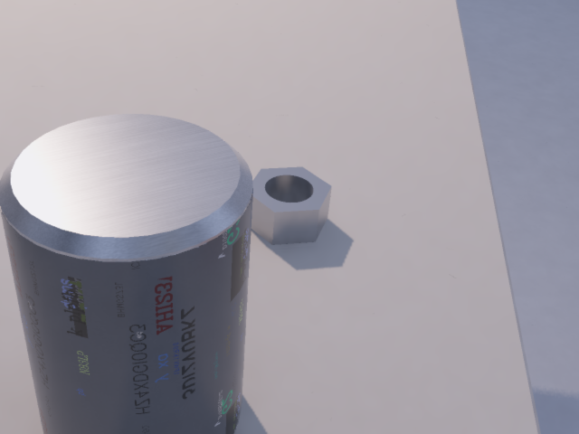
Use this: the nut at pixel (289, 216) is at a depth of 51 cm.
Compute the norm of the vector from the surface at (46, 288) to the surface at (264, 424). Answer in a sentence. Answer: Between the surface at (46, 288) and the surface at (264, 424), the distance is 16 cm.
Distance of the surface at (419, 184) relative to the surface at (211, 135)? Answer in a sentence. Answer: The direct distance between the surface at (211, 135) and the surface at (419, 184) works out to 30 cm.
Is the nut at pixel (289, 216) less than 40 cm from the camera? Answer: no
